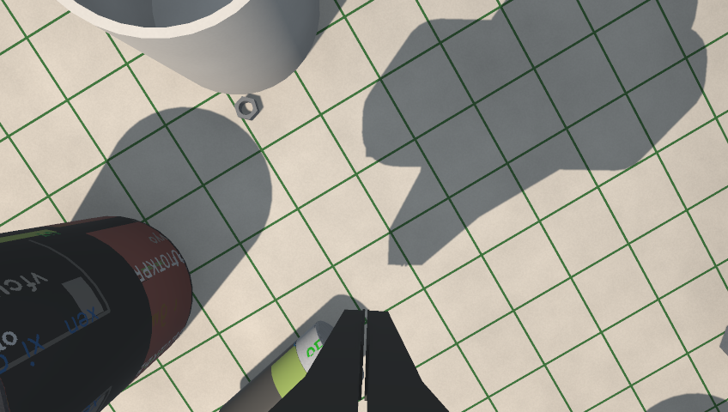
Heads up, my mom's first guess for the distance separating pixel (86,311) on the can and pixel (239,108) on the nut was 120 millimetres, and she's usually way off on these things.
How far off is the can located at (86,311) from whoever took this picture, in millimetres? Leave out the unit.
120
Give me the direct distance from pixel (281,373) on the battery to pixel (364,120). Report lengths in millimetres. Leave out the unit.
121
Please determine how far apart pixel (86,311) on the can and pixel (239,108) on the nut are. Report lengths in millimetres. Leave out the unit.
105
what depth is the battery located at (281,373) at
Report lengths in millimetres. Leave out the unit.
171
